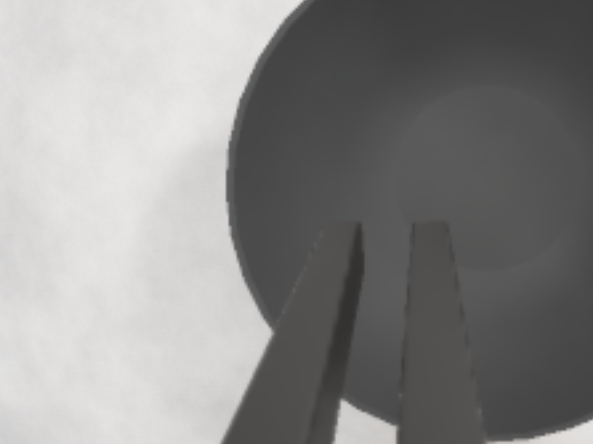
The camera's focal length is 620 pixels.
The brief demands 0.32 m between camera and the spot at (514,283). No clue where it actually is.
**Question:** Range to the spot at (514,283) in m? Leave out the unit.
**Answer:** 0.244

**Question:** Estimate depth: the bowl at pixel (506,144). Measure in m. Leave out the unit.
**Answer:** 0.236

